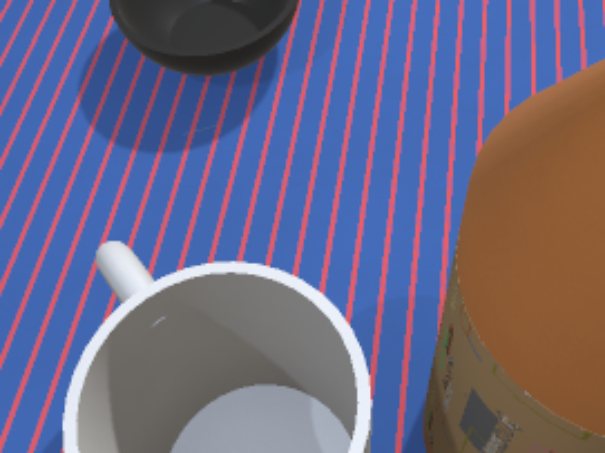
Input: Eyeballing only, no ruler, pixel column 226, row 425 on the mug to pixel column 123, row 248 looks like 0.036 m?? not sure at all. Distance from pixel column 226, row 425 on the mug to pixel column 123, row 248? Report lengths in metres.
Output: 0.078
